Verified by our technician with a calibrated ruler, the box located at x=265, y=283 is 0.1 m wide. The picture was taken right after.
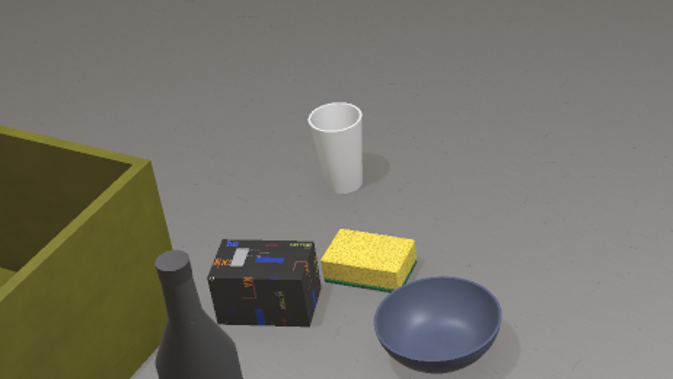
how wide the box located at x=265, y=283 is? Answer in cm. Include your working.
Real size = 10.0 cm (from the question)
No estimate is needed, so the answer is 10.0 cm.
